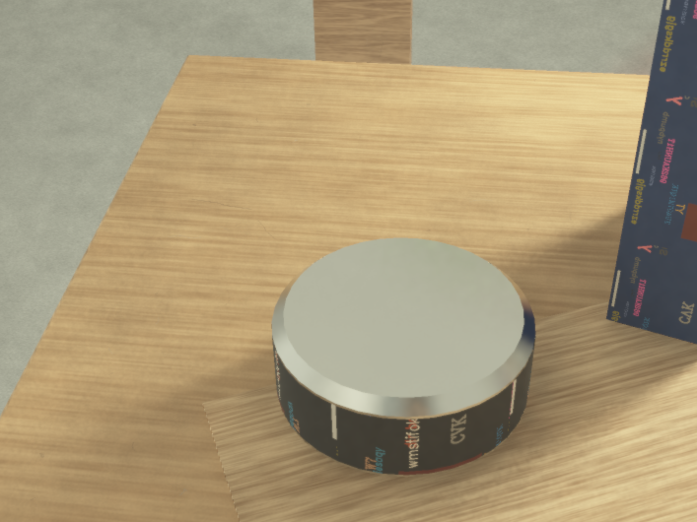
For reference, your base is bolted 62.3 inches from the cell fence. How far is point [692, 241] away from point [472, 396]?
3.8 inches
